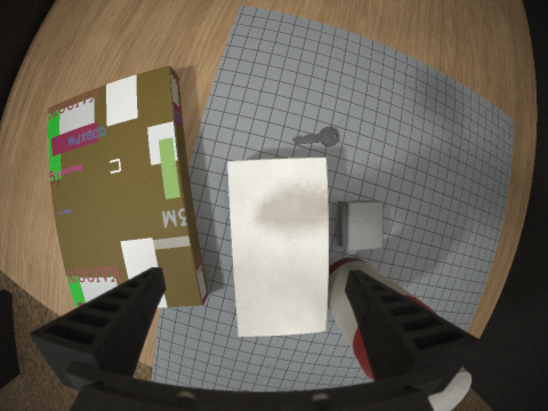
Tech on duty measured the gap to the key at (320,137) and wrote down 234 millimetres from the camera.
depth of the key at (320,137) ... 234 millimetres
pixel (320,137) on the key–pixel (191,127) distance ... 120 millimetres
